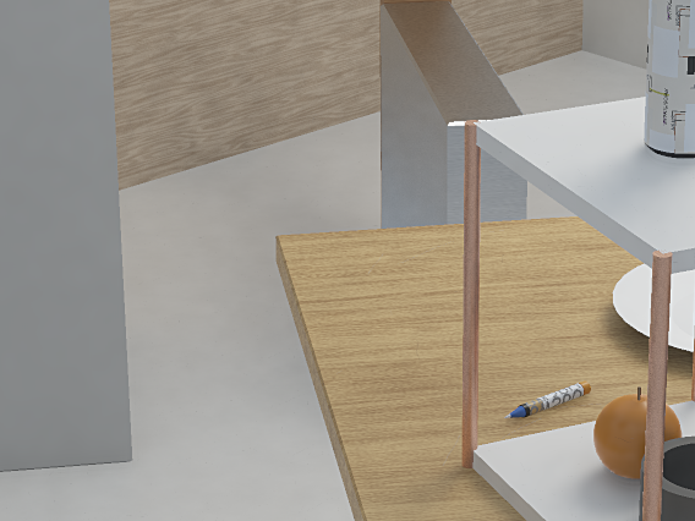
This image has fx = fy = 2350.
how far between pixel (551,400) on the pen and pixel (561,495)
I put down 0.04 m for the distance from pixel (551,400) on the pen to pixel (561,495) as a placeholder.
0.17 m
